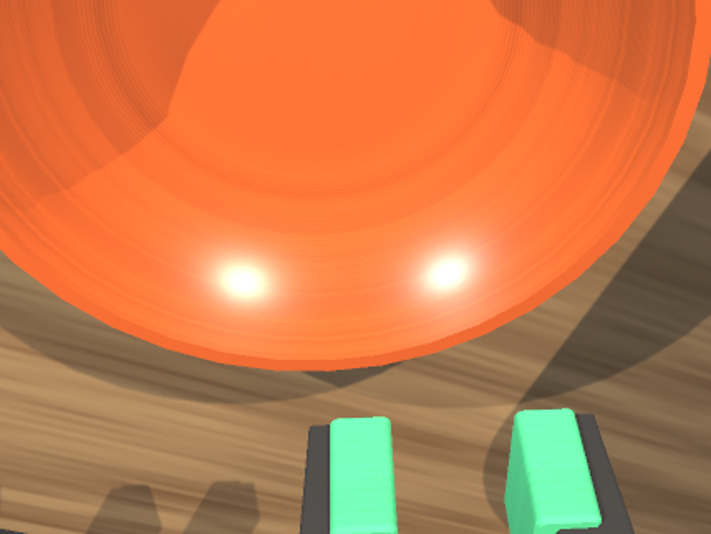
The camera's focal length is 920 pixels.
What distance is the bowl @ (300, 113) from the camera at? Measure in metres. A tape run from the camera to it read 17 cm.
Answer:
0.17 metres
